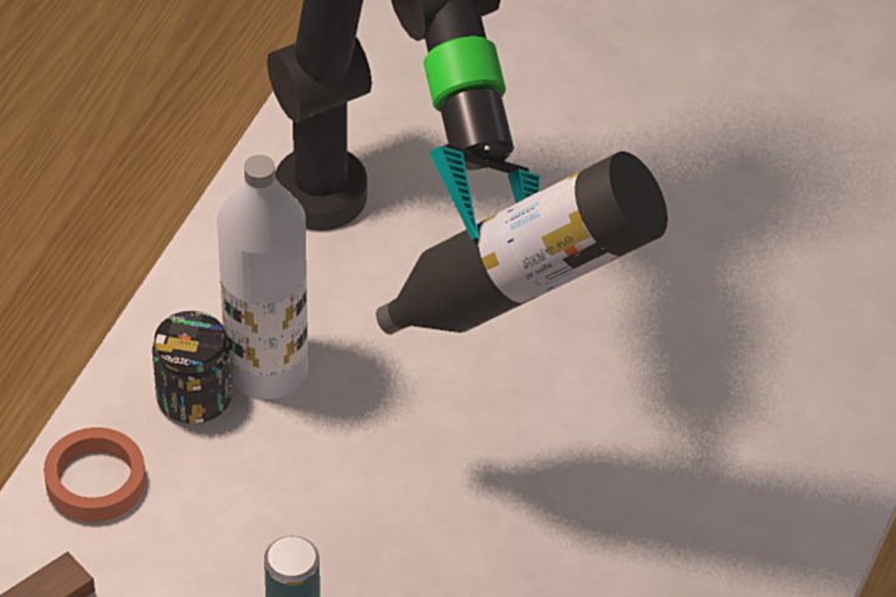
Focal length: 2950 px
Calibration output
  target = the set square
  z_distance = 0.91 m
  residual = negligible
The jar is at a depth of 2.99 m.
